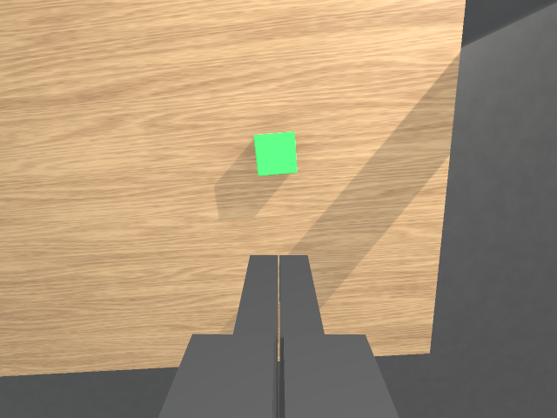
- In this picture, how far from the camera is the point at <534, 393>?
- I'd say 139.3cm.
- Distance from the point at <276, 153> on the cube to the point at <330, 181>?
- Roughly 11.9cm.
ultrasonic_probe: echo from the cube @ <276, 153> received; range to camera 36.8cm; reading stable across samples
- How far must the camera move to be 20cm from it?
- Going by the figure you gave, it's 16.8cm.
